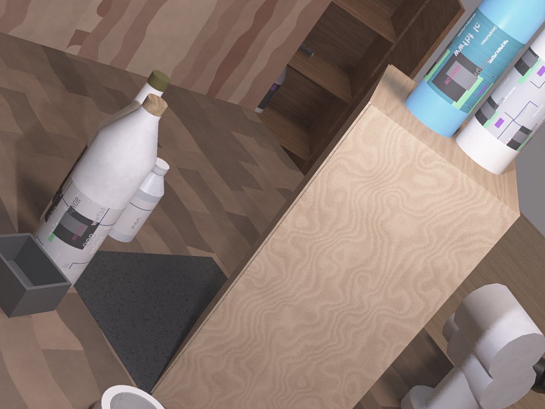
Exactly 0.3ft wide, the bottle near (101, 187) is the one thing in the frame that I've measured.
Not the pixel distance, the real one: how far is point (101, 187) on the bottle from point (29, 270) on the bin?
around 0.6ft
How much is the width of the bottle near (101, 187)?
0.3ft
